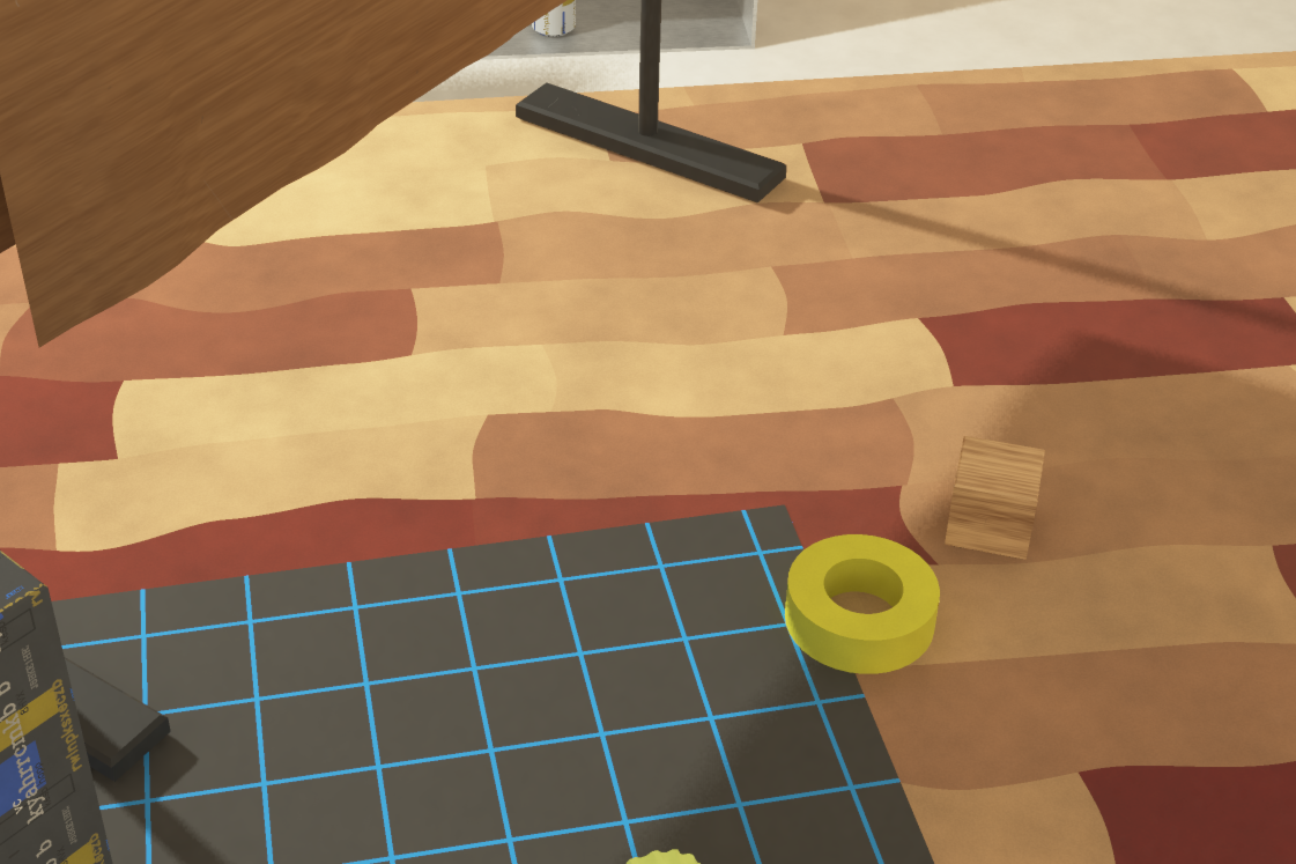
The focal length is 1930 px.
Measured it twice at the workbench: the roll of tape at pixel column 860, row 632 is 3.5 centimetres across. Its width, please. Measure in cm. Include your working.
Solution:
Actual size = 3.5 cm (given)
No estimate is needed, so the answer is 3.5 cm.
